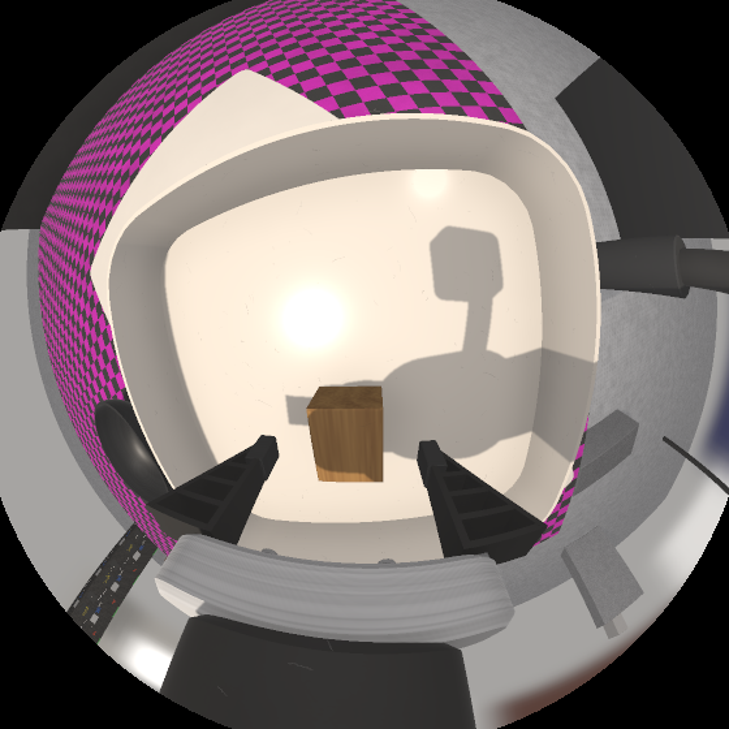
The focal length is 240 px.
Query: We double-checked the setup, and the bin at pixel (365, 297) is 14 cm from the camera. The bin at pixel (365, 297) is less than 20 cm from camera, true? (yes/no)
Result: yes
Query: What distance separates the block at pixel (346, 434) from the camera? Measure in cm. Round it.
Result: Depth: 13 cm.
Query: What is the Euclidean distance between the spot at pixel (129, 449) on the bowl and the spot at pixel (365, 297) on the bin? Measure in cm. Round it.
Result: It comes to 32 cm.
